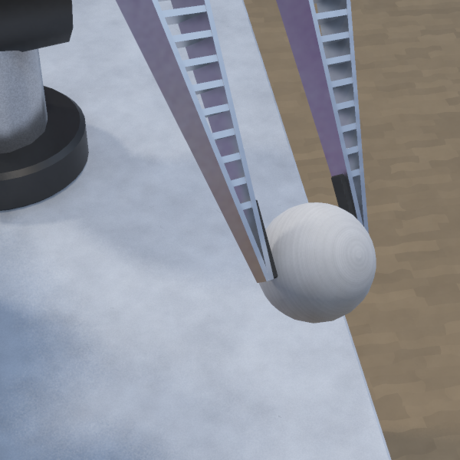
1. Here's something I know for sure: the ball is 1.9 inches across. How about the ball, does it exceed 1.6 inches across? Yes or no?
Yes.
